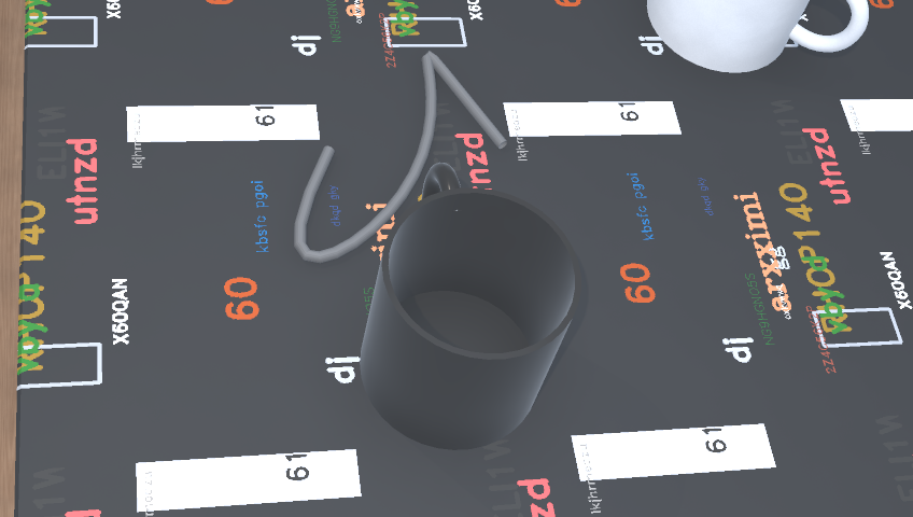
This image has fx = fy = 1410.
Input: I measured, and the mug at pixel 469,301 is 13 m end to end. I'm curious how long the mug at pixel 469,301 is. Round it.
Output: I think there's been a mix-up: it looks like 13 centimetres, not 13 m.
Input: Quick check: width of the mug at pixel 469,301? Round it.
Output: Roughly 9 centimetres
